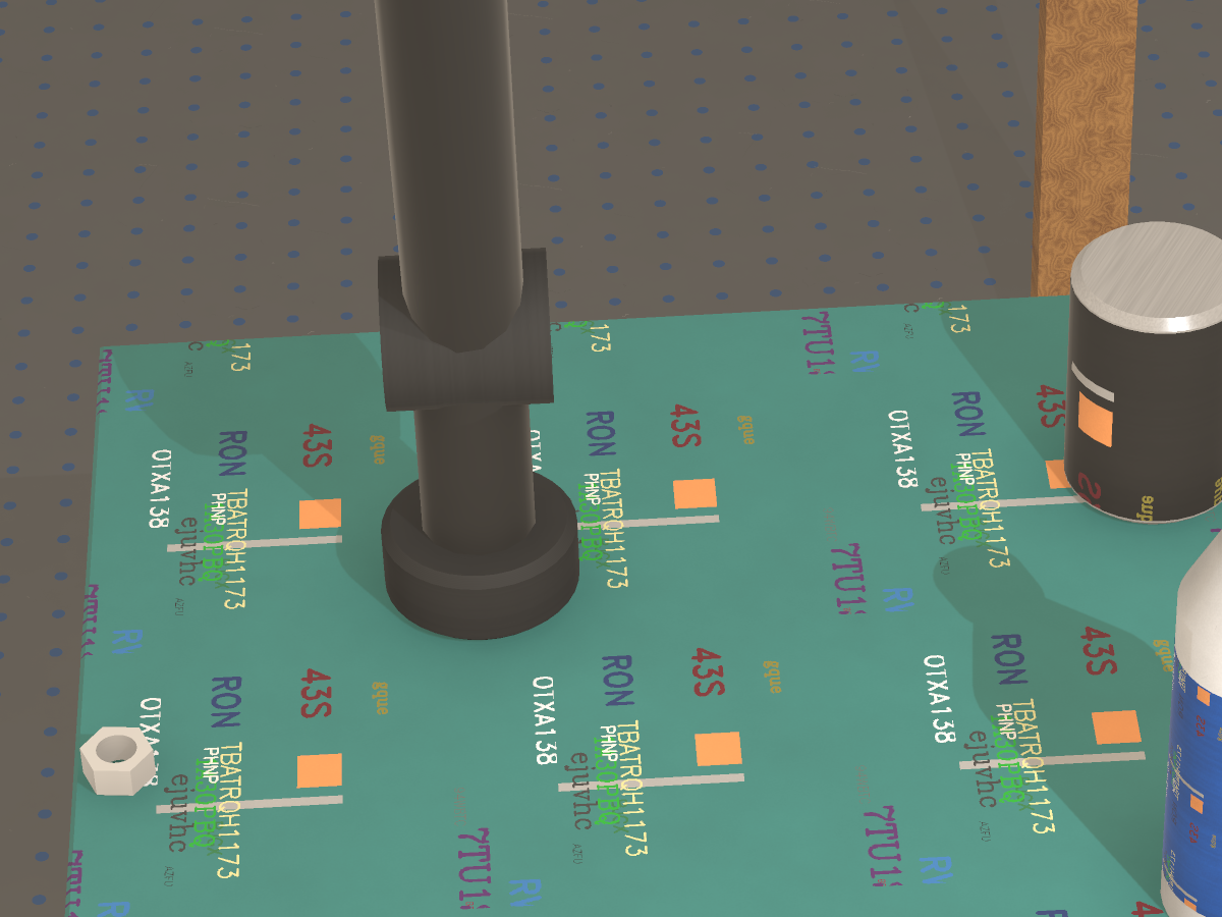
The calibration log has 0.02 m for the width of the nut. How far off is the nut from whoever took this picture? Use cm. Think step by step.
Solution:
Real span = 2.0 cm, as given
Edge pixels: (81, 761), (154, 761)
Span in pixels = 154 - 81 = 73 px
Focal length ≈ 4740 px
Depth = focal length × real span / span in pixels = 4740 × 2.0 / 73 = 129.9 cm
